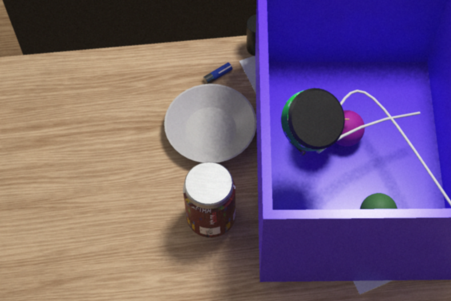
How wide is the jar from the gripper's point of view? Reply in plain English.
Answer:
Just about 7.2 cm.
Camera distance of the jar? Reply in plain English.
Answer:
It's 121.9 cm away.
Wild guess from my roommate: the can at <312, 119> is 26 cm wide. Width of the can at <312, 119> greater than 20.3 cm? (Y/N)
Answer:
N
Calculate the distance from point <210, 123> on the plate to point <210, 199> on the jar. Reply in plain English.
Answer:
My estimate is 21.9 cm.
